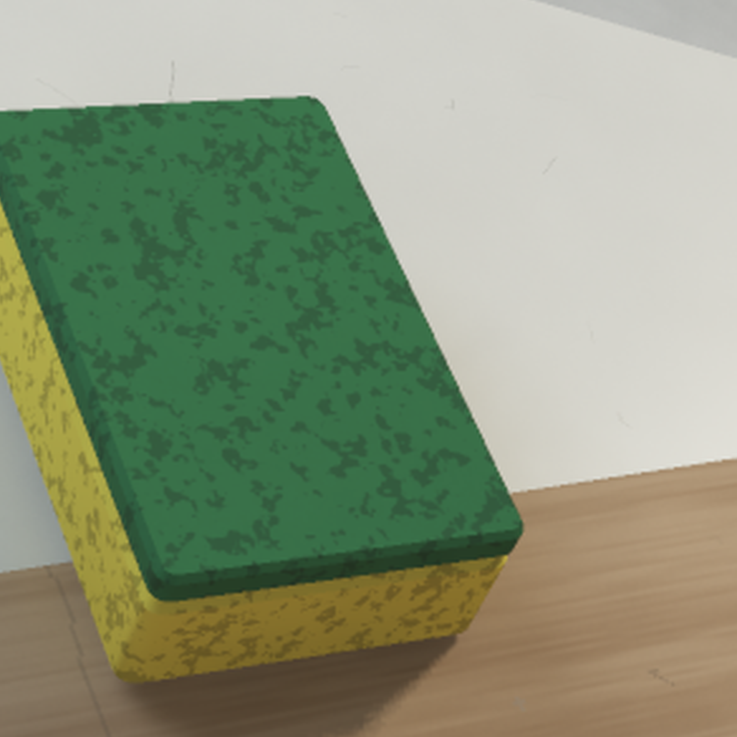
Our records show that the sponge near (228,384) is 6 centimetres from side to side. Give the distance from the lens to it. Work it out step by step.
Real size = 6.0 cm (as stated)
Endpoints: (32, 443), (416, 303)
Size in the image = √((416 - 32)² + (443 - 303)²) = 409 px
Focal length ≈ 2730 px
Depth = focal length · real size / size in the image = 2730 · 6.0 / 409 = 40.0 cm
